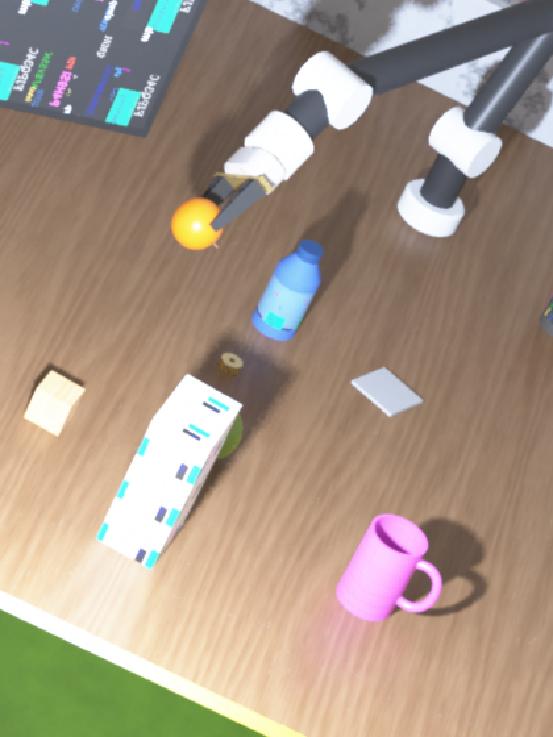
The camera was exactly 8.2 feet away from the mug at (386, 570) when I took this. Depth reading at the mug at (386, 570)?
8.2 feet.
